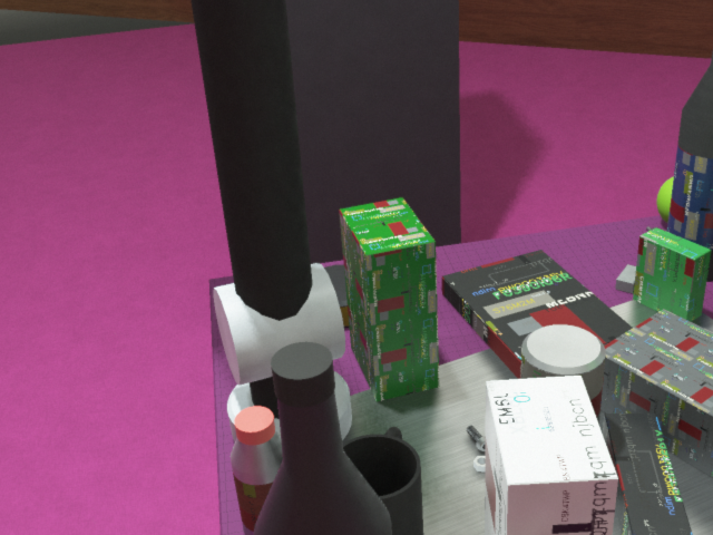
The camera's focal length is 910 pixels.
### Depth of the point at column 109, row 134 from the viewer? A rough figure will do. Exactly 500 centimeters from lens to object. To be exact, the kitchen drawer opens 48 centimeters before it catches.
500 centimeters

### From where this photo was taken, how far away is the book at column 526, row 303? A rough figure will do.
132 centimeters

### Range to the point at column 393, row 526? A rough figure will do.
92 centimeters

